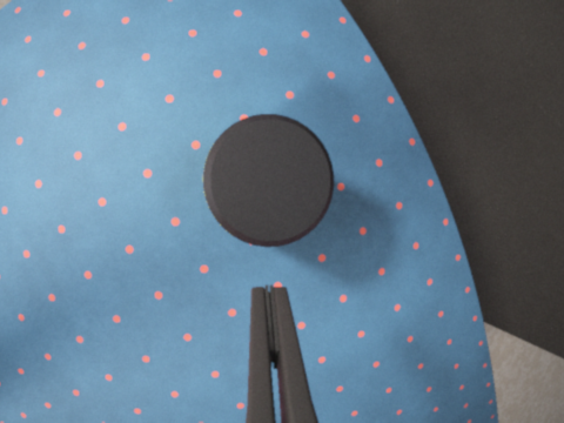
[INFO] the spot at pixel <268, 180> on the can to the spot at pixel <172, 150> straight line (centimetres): 13
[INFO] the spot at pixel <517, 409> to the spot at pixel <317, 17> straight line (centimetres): 283.6
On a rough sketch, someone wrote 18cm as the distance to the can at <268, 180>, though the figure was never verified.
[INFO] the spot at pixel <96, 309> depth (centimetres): 25.2
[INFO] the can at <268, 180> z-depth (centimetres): 17.1
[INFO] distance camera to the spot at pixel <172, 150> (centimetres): 26.2
